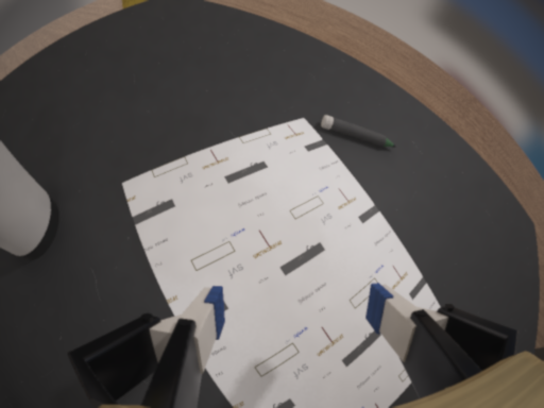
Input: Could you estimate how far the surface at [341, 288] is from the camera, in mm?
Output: 182mm.
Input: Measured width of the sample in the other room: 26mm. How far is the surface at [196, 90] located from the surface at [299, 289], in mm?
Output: 249mm.
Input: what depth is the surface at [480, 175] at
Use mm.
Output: 325mm.
